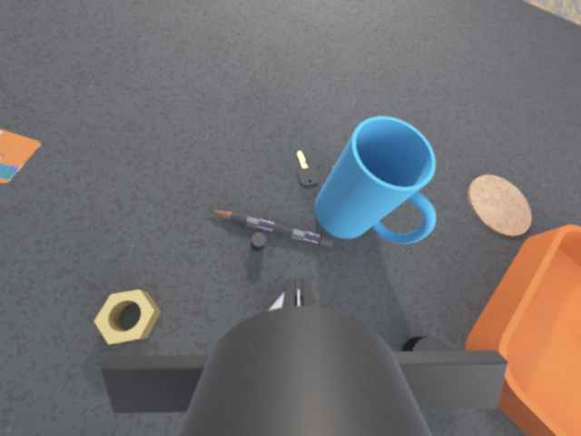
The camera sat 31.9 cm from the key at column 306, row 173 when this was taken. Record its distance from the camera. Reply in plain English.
31.9 cm, going by the figure you gave.
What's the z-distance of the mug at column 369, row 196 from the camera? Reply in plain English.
Depth: 21 cm.
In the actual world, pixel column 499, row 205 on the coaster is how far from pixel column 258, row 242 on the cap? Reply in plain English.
Straight line: 32.6 cm.
